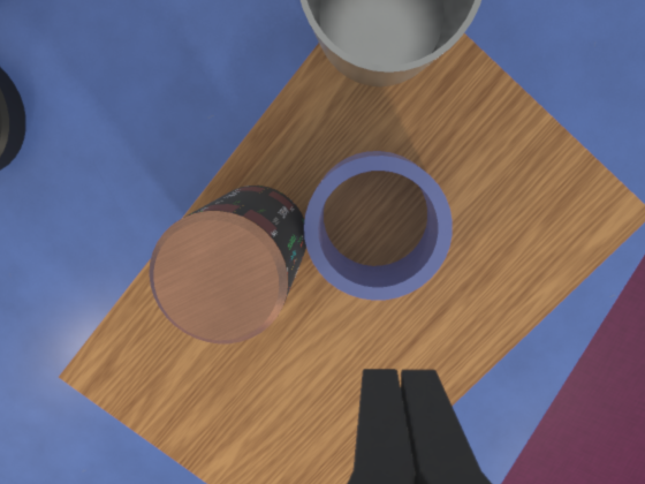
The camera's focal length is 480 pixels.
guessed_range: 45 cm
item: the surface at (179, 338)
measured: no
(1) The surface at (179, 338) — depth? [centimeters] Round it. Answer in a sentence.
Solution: I'd estimate 39 cm.
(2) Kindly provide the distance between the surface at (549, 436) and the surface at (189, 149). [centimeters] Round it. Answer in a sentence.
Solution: It comes to 122 cm.
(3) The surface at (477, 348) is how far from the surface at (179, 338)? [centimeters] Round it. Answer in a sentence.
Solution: I'd say 23 cm.
